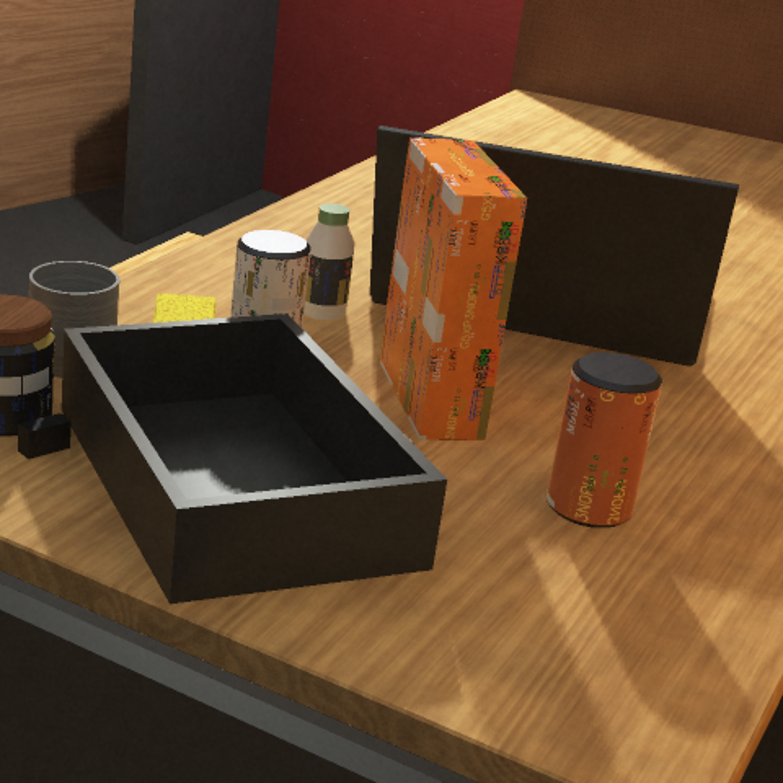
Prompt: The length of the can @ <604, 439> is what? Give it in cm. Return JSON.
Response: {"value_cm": 13.2}

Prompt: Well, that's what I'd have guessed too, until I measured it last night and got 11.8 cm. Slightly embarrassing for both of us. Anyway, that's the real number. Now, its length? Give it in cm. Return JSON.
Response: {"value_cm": 11.8}

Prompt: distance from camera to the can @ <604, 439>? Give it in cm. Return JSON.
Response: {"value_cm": 100.1}

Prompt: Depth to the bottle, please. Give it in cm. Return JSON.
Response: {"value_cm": 131.4}

